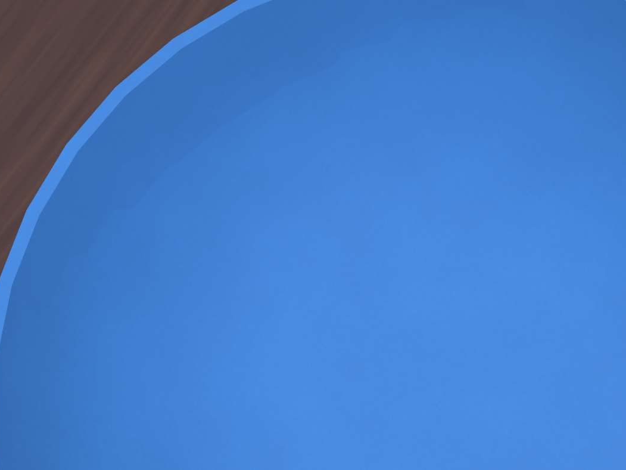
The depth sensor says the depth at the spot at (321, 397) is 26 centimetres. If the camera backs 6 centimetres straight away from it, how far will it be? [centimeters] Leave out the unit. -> 32
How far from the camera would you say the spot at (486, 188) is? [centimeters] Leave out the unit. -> 26.5
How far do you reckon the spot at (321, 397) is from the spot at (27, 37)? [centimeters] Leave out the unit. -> 9
